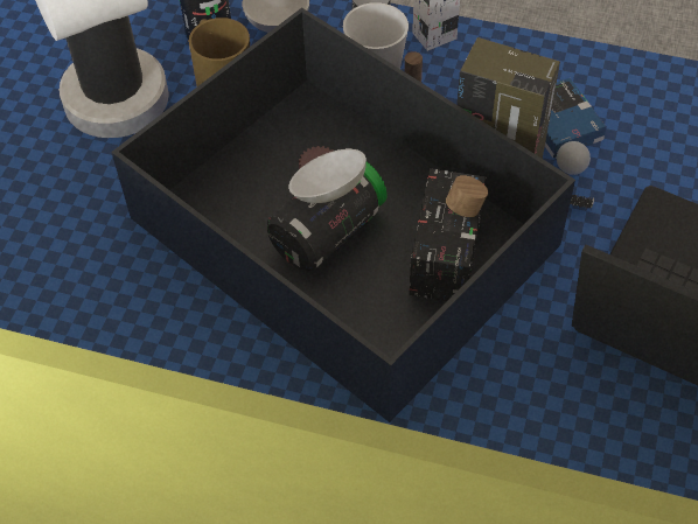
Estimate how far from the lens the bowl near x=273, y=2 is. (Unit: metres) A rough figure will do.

1.53m

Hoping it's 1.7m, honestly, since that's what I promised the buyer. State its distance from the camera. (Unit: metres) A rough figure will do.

1.53m

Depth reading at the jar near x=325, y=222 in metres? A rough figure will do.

1.24m

